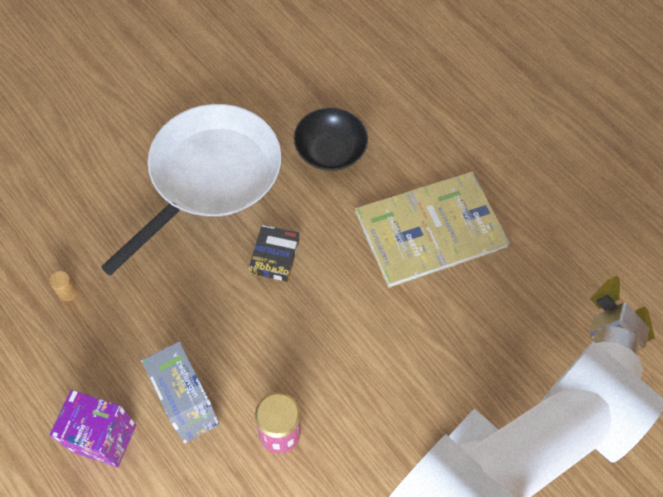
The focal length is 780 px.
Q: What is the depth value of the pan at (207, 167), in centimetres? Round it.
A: 144 centimeters
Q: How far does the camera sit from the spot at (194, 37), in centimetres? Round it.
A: 159 centimeters
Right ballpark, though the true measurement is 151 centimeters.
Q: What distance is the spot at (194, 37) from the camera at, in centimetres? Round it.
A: 151 centimeters
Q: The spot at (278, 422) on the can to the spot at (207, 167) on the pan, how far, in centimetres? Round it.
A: 51 centimeters
